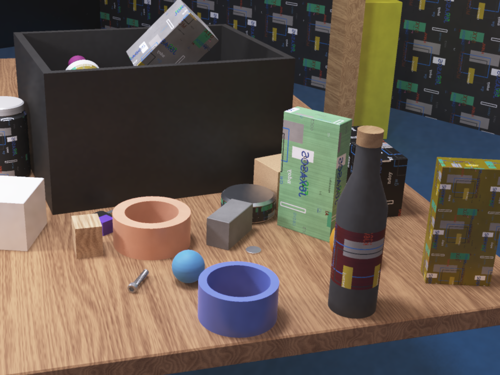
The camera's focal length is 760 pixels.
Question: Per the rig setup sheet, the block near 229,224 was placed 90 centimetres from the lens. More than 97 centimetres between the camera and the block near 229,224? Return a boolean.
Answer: False

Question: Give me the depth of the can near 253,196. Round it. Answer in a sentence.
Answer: The can near 253,196 is at a depth of 99 centimetres.

